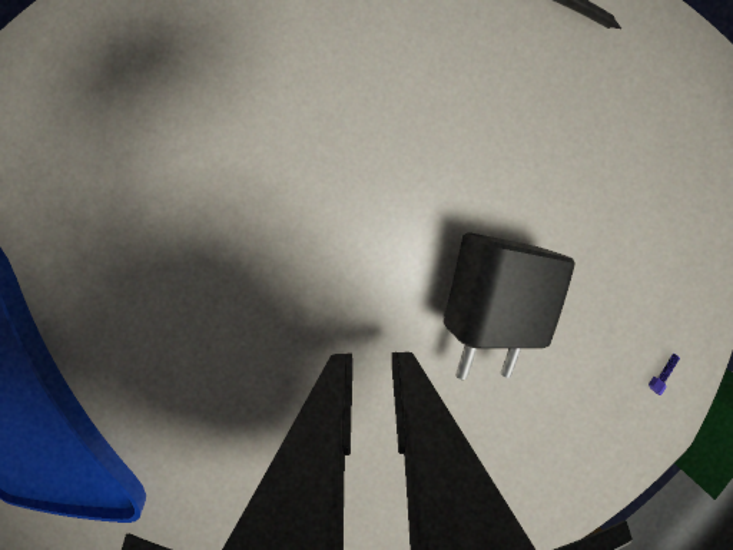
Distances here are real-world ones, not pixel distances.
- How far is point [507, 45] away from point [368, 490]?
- Approx. 189 mm
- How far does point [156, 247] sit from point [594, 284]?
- Approx. 167 mm
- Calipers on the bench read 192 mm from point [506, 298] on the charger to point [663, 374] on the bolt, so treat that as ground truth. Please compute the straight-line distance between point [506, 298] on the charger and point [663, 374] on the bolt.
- 192 mm
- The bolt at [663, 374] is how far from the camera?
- Approx. 148 mm
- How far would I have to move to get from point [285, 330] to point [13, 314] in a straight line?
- Approx. 111 mm
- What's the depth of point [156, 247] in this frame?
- Approx. 82 mm
